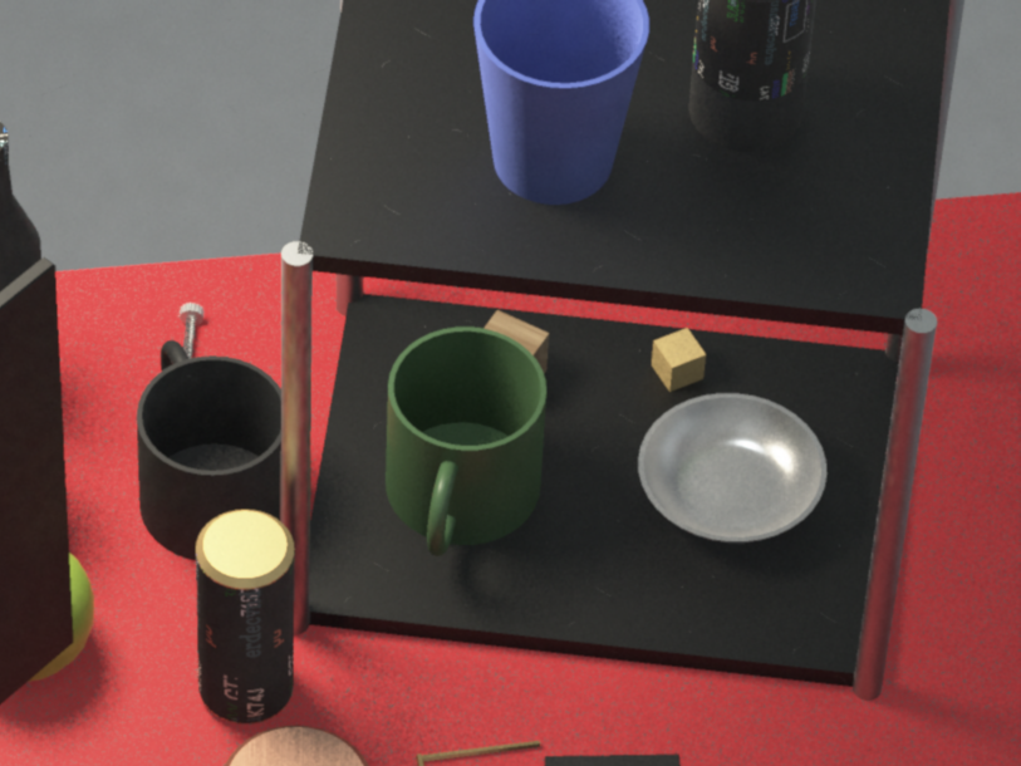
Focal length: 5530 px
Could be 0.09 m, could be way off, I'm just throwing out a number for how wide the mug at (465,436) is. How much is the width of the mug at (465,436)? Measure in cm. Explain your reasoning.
Distance from the camera ≈ 308.1 cm
Opposite edges: (387, 439), (542, 443)
Size in the image = √((542 − 387)² + (443 − 439)²) = 155 px
Physical size = distance from the camera × size in the image / focal length = 308.1 × 155 / 5530 = 8.6 cm
